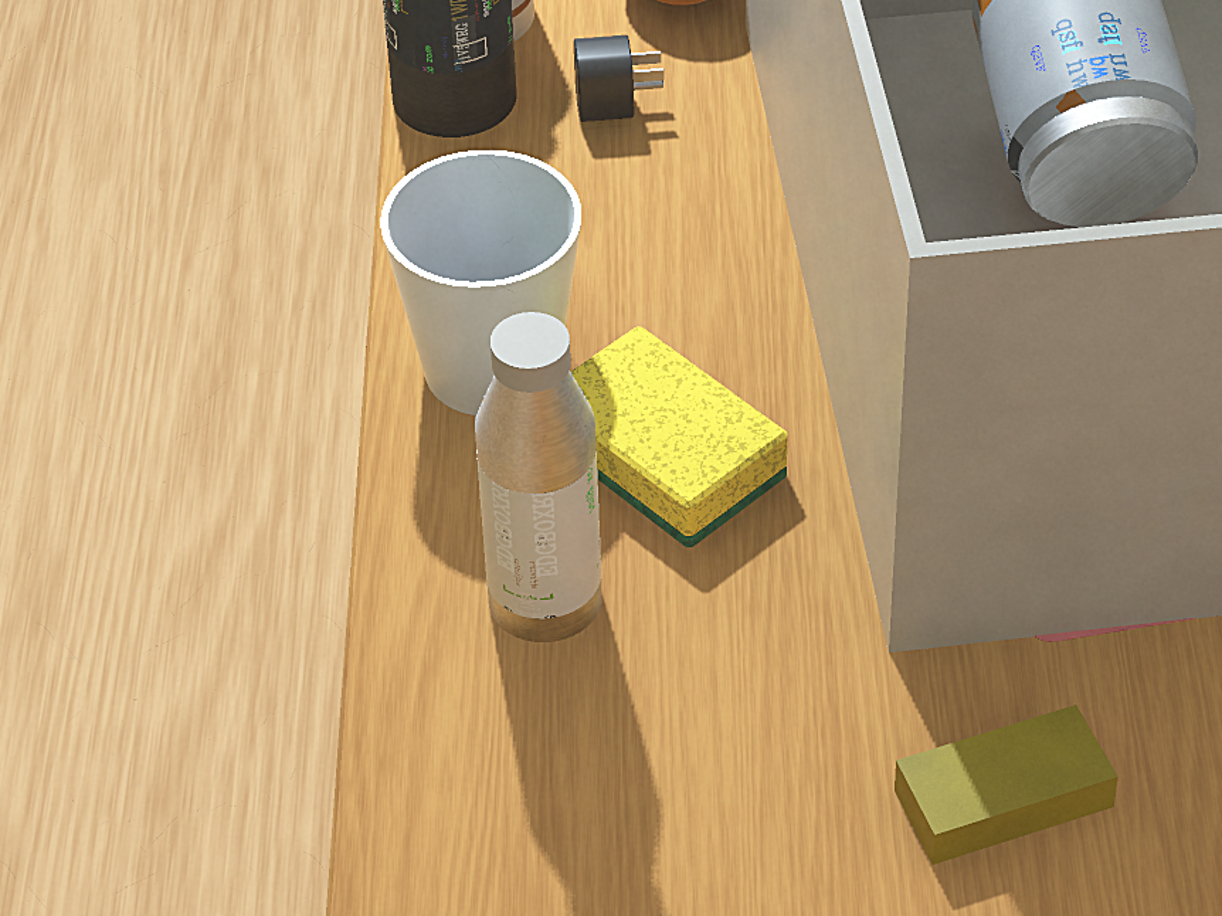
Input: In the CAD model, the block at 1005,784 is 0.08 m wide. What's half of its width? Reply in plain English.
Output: Going by the figure you gave, it's 0.04 m.
